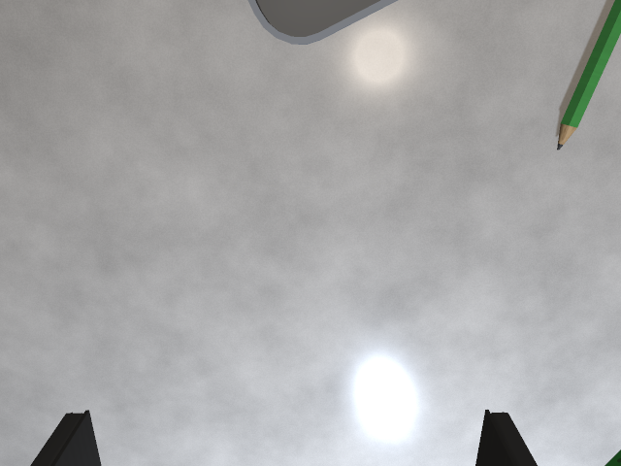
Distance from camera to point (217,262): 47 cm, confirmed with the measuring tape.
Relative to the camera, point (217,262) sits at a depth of 47 cm.
